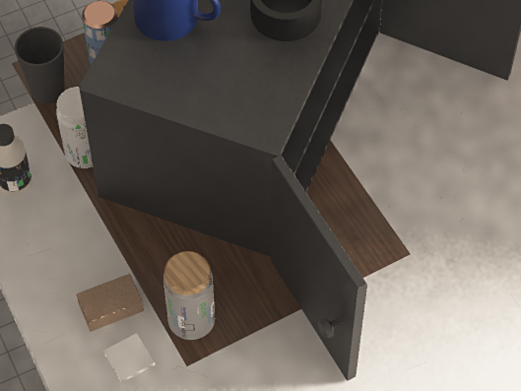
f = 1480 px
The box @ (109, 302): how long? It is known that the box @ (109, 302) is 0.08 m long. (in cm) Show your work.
Real size ≈ 8.0 cm (given)
There's nothing to calculate: the length is 8.0 cm.
